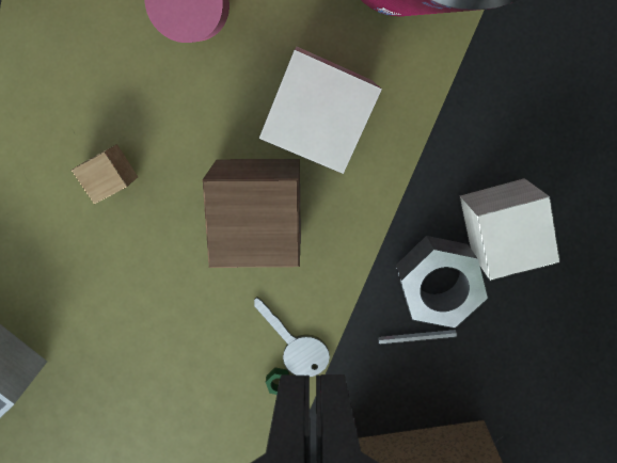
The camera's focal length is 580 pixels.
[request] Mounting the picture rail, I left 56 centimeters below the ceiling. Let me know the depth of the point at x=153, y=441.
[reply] 34.1 centimeters.
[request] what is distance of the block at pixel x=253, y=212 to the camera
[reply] 25.2 centimeters.
